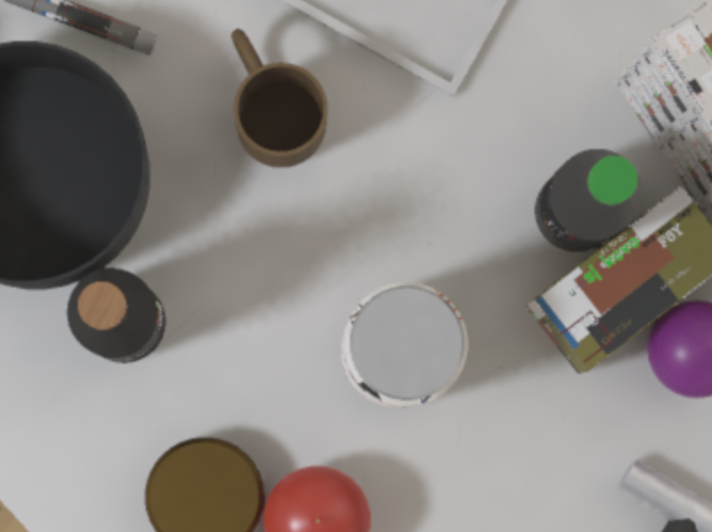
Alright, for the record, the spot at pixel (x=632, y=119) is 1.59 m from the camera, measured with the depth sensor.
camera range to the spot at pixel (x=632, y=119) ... 1.59 m
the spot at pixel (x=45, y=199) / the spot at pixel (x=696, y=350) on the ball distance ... 0.39 m
